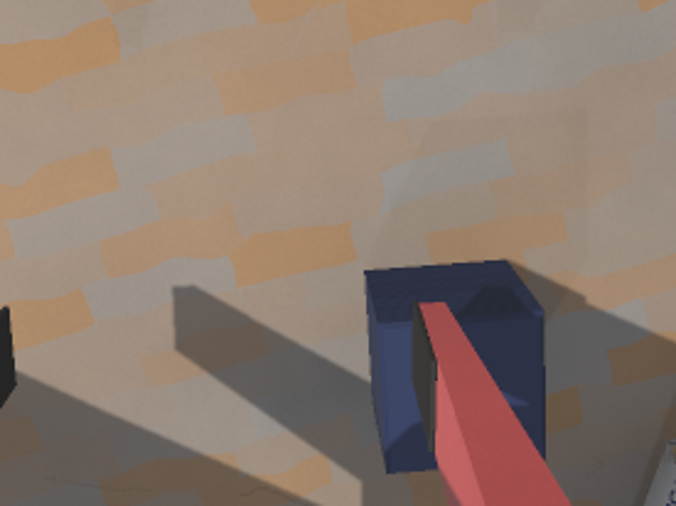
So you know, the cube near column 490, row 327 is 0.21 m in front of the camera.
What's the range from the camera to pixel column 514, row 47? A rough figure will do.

Depth: 0.23 m.

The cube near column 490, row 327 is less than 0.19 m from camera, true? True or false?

false

